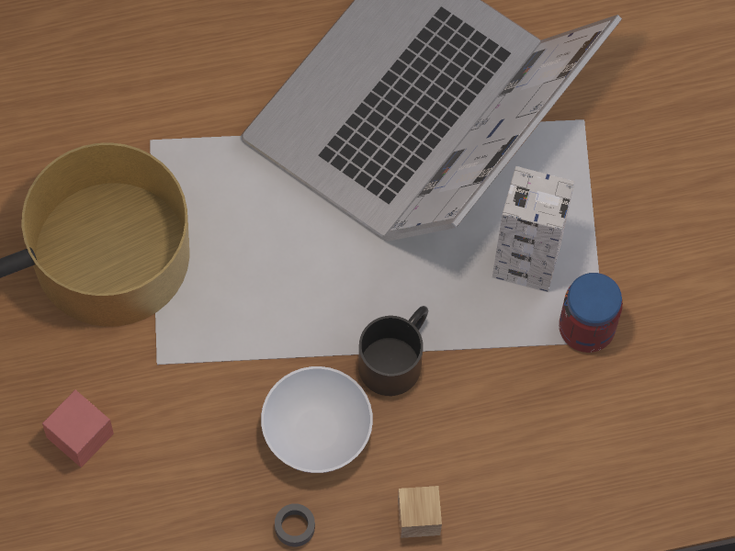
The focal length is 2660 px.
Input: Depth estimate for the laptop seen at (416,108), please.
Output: 337 cm
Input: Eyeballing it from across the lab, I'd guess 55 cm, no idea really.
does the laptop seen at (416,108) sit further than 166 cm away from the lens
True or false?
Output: true
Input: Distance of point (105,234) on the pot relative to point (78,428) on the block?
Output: 28 cm
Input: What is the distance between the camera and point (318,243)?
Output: 332 cm
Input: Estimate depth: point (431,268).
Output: 331 cm
